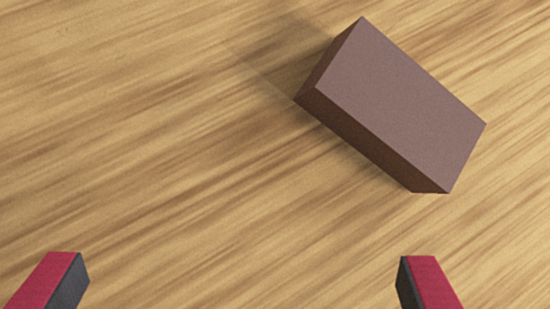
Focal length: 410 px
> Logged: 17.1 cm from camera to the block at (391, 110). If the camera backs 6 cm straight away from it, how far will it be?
23.1 cm.
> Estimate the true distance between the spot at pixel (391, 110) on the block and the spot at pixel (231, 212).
Approx. 8 cm.
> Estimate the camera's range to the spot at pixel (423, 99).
Approx. 17.6 cm.
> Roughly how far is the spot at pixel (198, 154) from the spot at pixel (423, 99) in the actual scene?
Approx. 9.9 cm.
